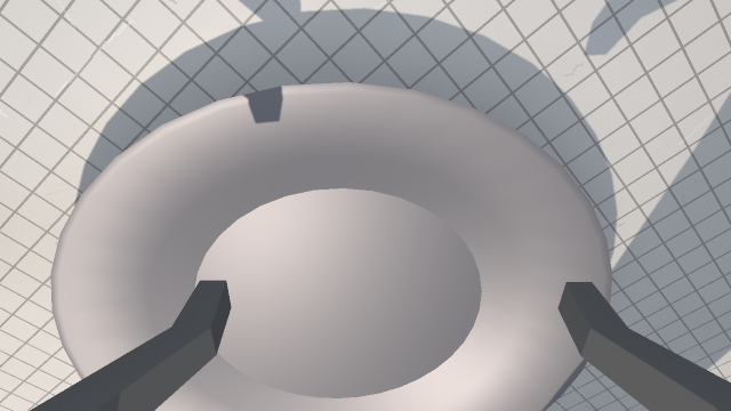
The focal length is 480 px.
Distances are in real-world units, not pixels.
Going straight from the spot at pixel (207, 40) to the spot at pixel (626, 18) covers 0.133 m.
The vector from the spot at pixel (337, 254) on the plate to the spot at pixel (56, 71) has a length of 0.115 m.
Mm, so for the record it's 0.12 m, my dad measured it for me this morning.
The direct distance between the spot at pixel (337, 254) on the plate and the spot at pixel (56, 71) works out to 0.12 m.
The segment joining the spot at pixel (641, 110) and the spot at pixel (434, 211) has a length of 0.085 m.
